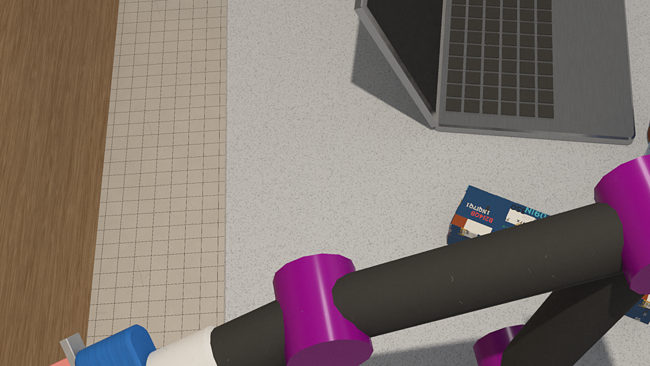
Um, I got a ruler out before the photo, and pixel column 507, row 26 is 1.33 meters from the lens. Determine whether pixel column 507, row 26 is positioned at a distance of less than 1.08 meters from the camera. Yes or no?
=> No.
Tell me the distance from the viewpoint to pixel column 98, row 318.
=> Approximately 2.1 meters.
